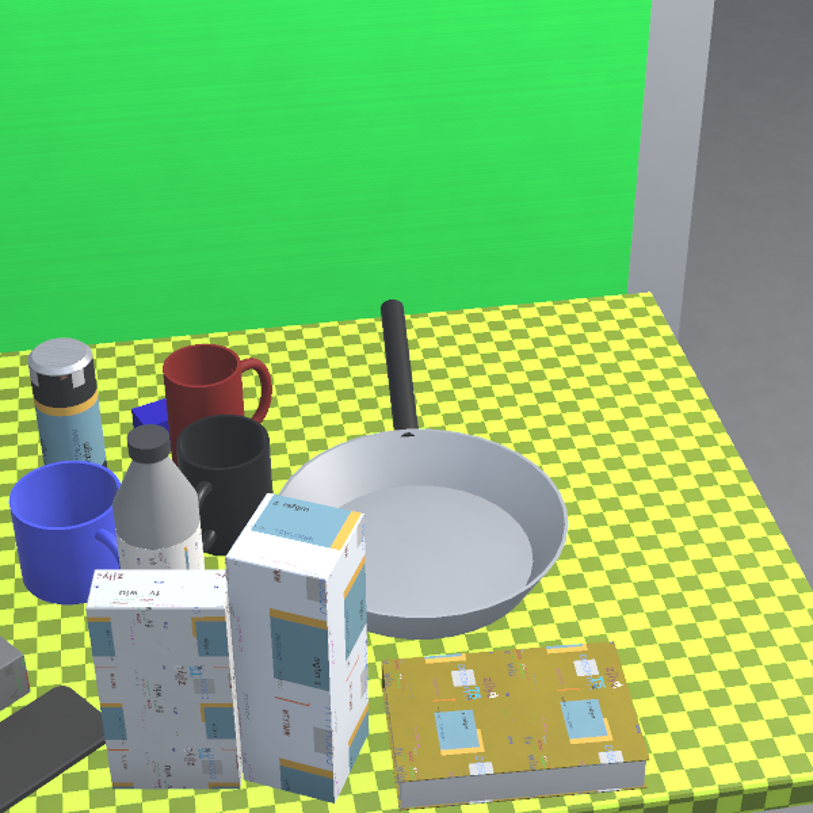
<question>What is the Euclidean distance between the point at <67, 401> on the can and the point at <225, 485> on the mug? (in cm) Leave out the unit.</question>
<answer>16</answer>
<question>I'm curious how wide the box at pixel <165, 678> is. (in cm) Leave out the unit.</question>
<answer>9</answer>
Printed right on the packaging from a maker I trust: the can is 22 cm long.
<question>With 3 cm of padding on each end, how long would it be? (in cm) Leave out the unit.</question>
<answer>28</answer>
